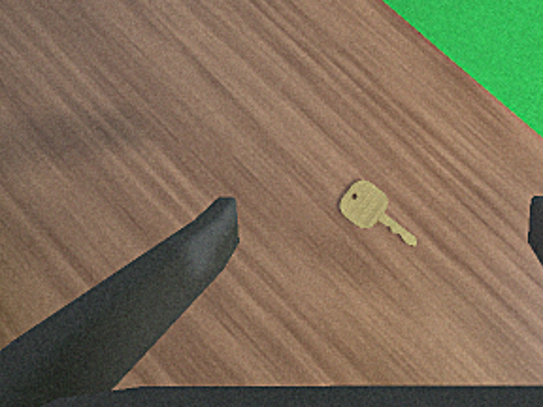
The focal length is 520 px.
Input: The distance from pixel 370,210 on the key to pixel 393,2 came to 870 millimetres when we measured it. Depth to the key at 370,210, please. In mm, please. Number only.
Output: 338
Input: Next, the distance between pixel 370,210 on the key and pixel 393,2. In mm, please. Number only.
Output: 870
